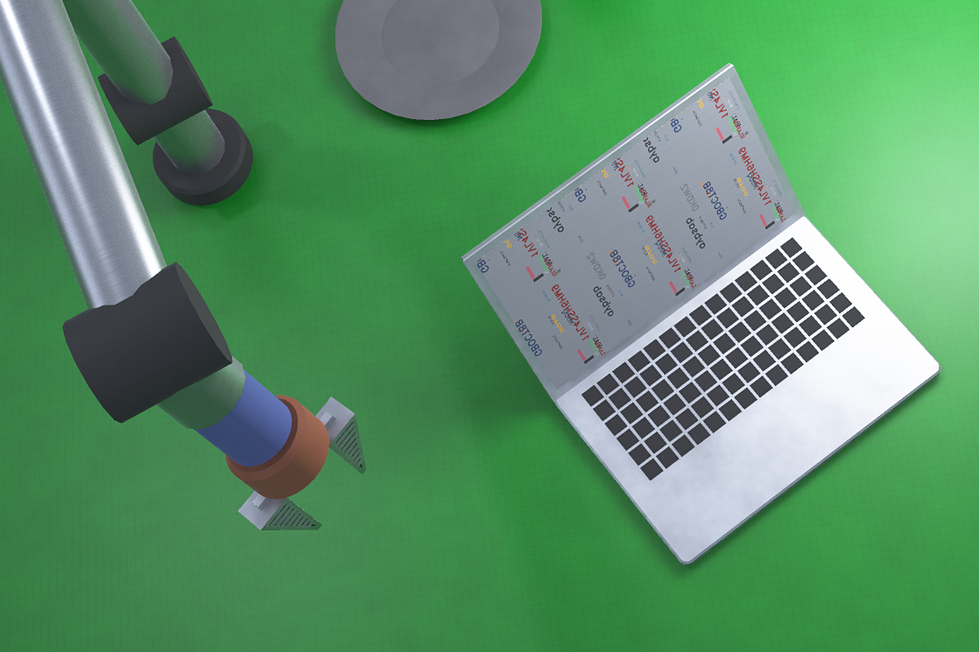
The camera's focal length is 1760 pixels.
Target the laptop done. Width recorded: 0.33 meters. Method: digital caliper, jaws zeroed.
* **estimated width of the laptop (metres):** 0.33
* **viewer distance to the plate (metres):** 2
